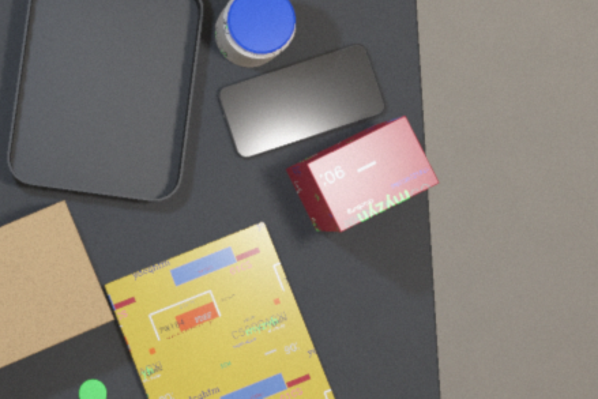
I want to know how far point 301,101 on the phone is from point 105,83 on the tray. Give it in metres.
Around 0.18 m.
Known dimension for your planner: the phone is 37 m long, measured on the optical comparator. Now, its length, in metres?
It looks closer to 0.14 m, so I'd double-check that 37 m.
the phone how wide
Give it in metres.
Around 0.07 m.
